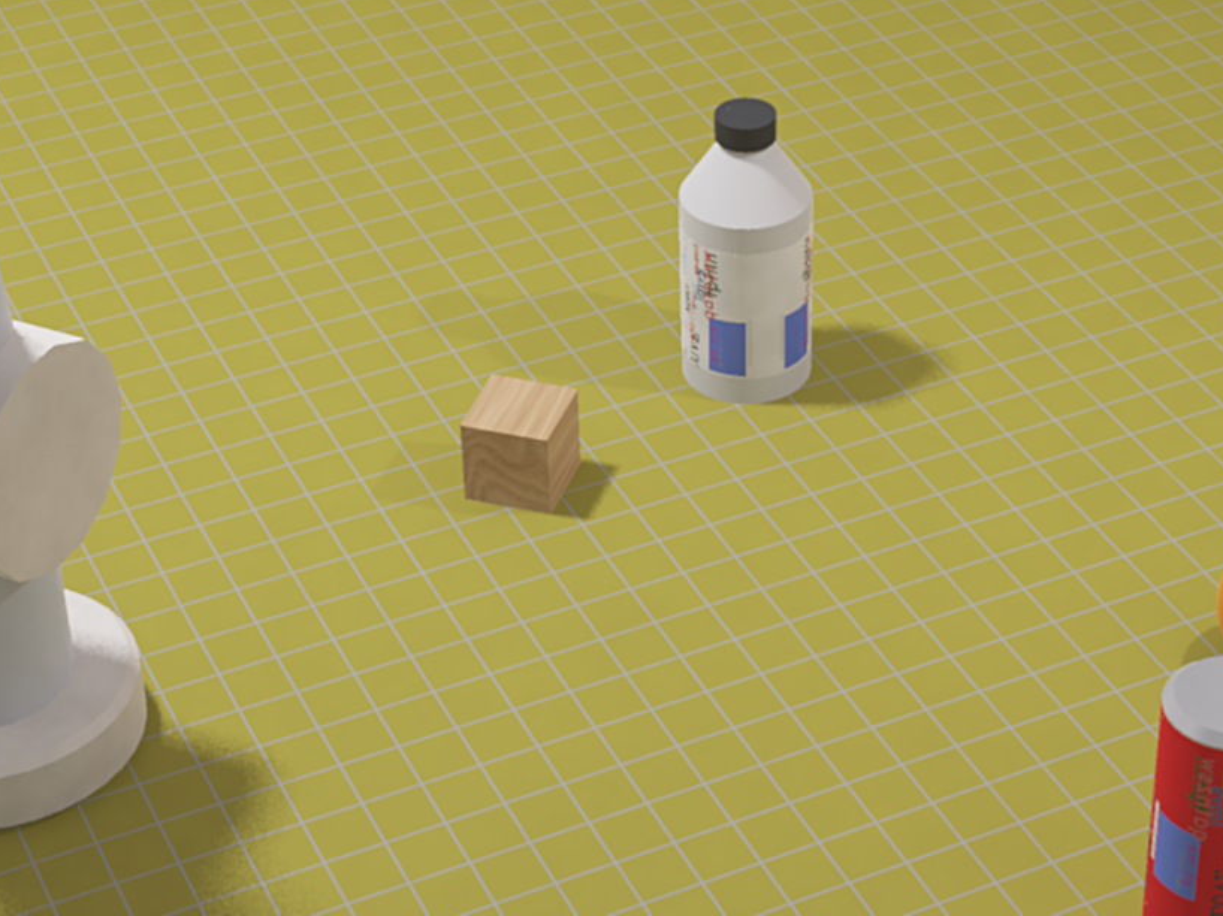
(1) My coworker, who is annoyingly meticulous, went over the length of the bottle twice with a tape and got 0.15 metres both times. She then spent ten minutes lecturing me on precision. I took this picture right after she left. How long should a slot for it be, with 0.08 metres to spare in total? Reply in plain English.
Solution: That comes to 0.23 metres.
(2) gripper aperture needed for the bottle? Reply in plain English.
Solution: 0.06 metres wide.
